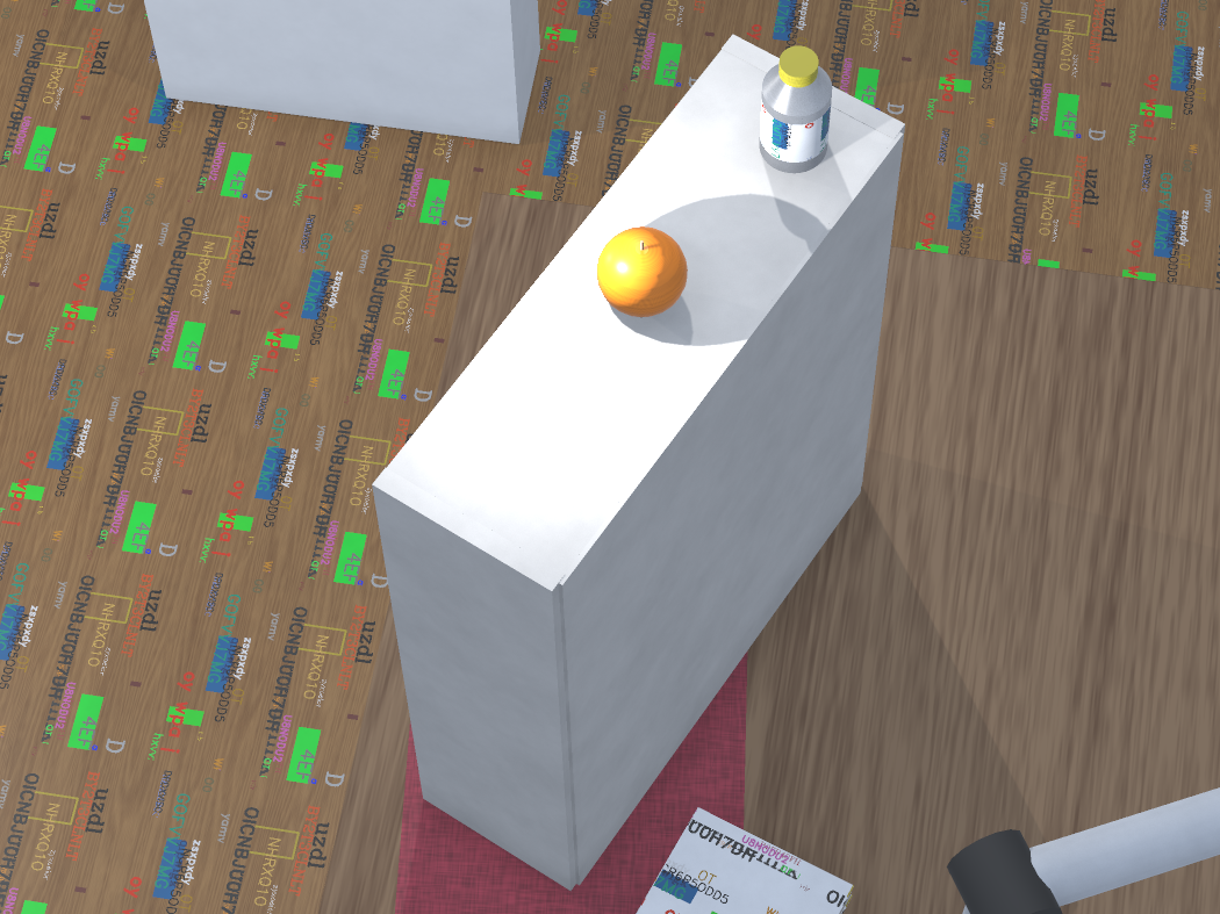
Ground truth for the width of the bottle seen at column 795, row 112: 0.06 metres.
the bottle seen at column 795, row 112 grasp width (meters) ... 0.06
